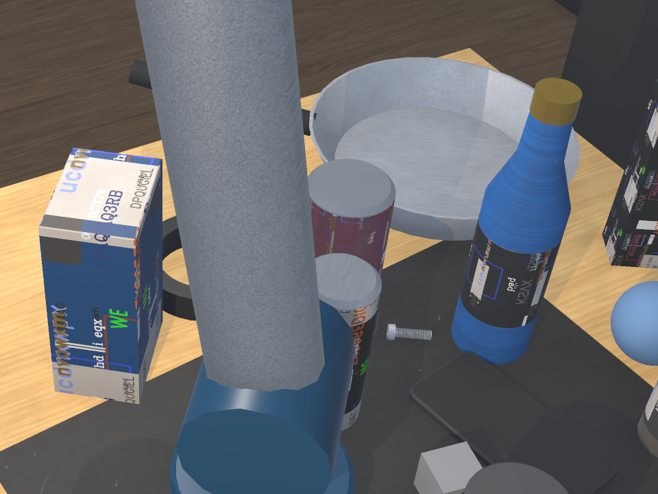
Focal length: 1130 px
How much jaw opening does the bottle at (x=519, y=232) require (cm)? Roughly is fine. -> 6 cm.
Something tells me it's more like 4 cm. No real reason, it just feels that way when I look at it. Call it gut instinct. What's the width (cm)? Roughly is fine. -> 6 cm.
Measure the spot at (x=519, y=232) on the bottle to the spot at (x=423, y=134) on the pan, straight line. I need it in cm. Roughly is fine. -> 31 cm.
